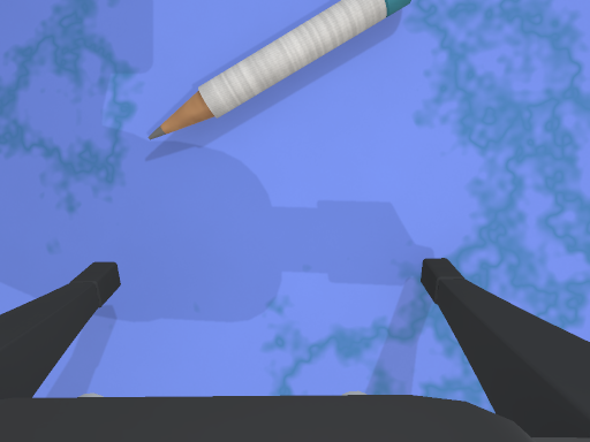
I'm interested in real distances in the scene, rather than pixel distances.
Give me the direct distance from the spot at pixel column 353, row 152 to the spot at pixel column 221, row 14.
7.4 centimeters.

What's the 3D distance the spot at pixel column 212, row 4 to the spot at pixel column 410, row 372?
15.8 centimeters.

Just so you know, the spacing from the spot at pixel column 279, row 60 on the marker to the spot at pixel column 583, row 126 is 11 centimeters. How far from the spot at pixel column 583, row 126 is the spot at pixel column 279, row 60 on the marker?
11 centimeters.

